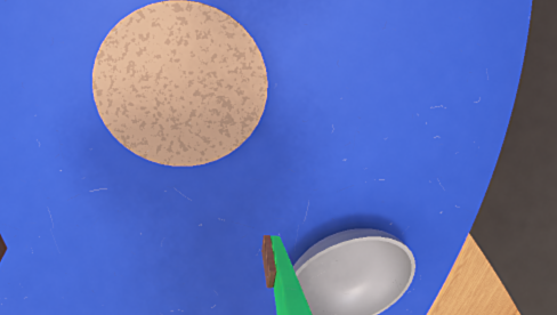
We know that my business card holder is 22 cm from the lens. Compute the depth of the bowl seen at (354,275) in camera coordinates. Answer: 27.5 cm
